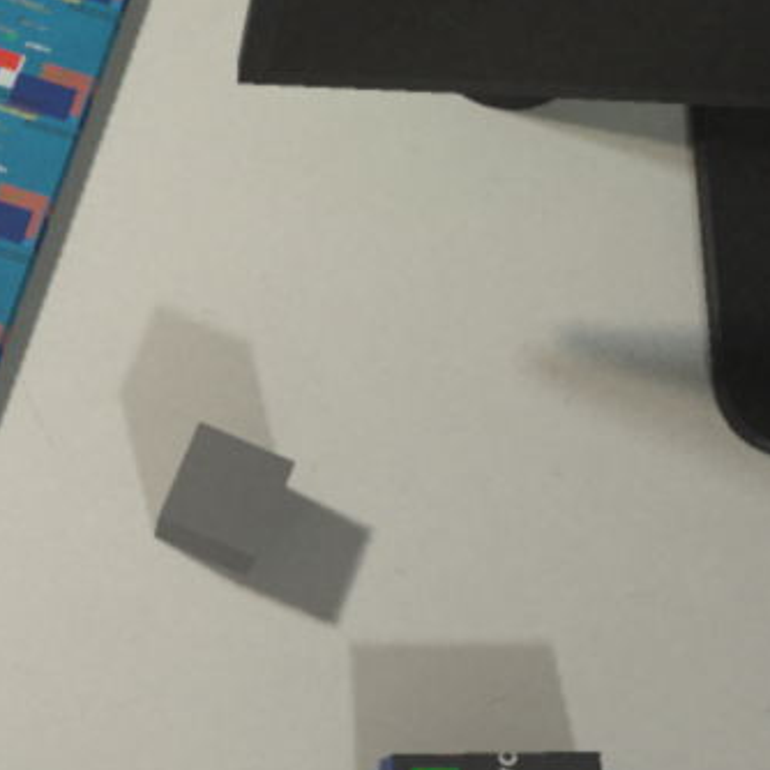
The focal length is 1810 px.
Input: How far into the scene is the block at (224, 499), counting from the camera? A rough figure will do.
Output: The block at (224, 499) is at a depth of 61 cm.
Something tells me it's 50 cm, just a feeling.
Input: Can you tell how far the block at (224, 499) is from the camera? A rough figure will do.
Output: The block at (224, 499) is at a depth of 61 cm.
